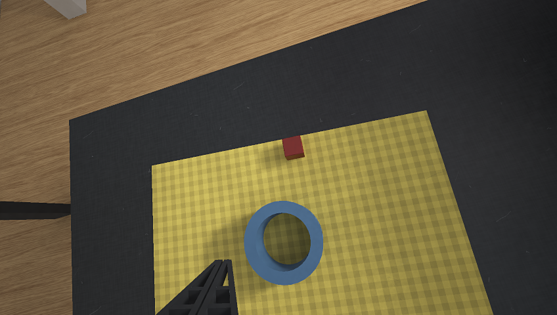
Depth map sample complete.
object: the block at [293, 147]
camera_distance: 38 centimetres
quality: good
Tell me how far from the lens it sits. 38 centimetres, as you mentioned.
